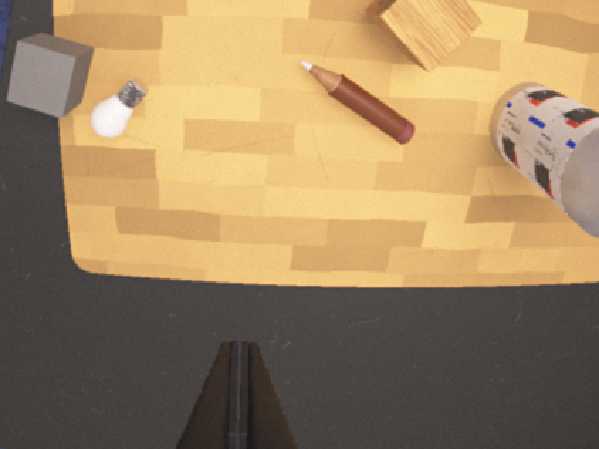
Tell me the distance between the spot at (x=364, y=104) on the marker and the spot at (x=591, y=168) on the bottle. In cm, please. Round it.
16 centimeters
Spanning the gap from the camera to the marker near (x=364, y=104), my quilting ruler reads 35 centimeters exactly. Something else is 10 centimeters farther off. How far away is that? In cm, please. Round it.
45 centimeters
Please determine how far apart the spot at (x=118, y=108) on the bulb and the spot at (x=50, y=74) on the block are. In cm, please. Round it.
5 centimeters
